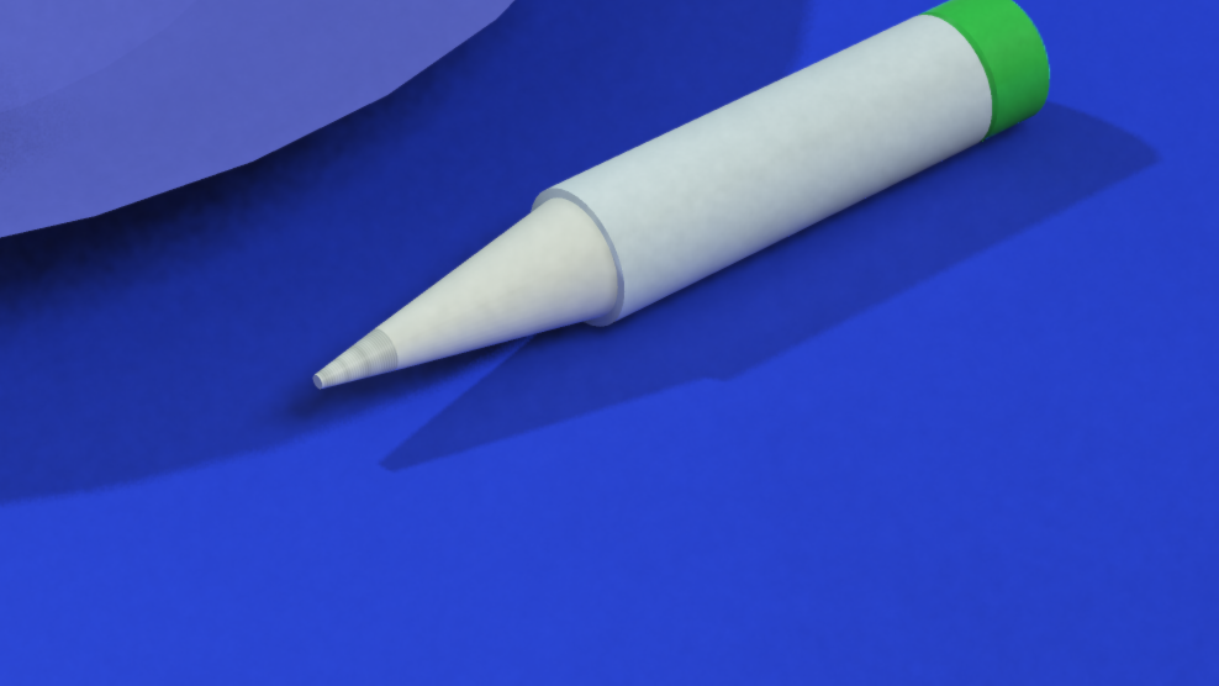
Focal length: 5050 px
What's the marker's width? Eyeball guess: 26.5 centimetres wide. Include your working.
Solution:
Depth ≈ 59.7 cm
Edges: (645, 143), (709, 274)
Apparent size = √((709 − 645)² + (274 − 143)²) = 146 px
True size = depth × apparent size ÷ focal length = 59.7 × 146 ÷ 5050 = 1.7 cm
